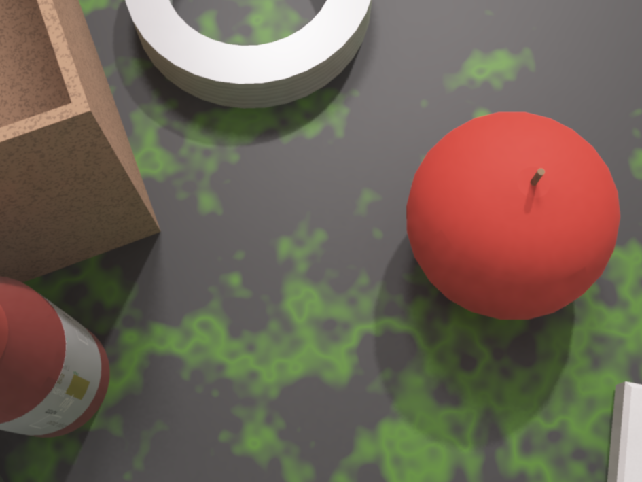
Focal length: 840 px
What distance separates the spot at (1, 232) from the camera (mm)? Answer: I'd estimate 303 mm.
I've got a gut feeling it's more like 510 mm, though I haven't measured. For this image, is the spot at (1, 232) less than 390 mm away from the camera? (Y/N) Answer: Y.
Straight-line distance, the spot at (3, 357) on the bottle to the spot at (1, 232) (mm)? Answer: Around 64 mm.
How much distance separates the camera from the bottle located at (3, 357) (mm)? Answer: The camera is 255 mm from the bottle located at (3, 357).
